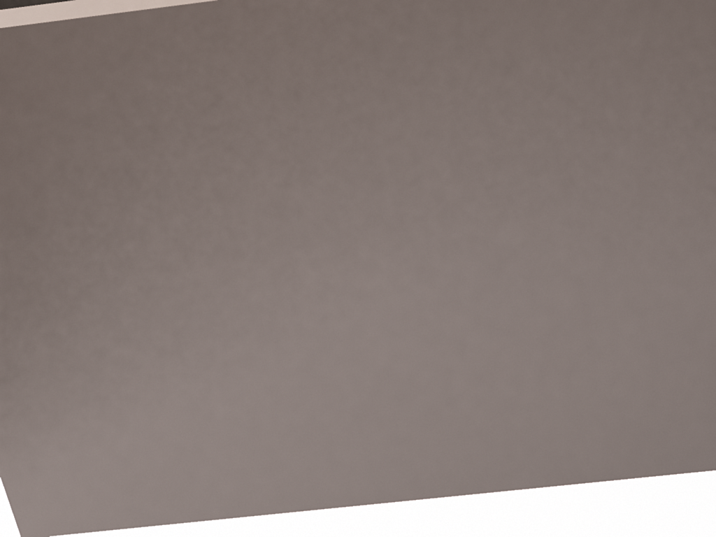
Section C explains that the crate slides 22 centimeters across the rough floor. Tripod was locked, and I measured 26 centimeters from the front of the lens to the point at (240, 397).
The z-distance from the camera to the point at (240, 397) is 26 centimeters.
